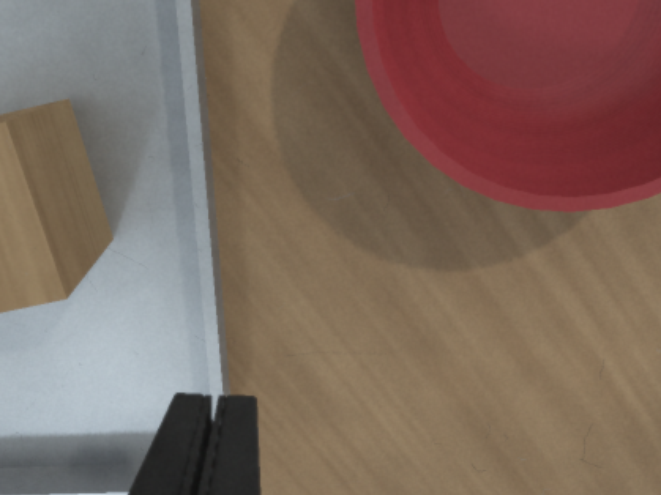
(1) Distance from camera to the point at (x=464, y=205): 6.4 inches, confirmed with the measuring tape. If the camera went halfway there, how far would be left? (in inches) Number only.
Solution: 3.2
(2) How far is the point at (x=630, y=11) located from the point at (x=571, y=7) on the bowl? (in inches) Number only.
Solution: 0.5
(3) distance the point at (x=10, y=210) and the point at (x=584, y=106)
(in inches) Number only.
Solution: 4.9
